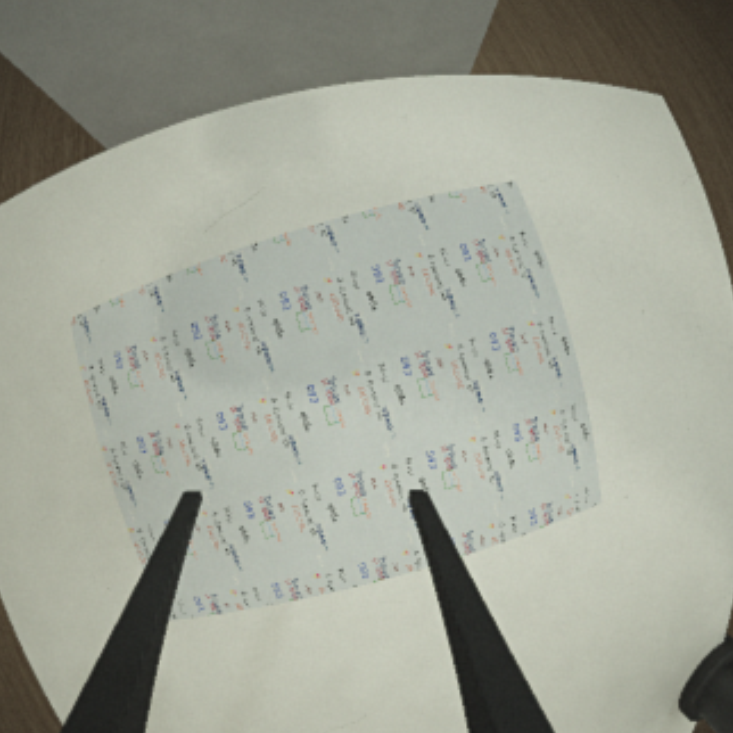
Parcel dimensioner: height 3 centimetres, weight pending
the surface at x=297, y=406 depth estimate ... 23 centimetres
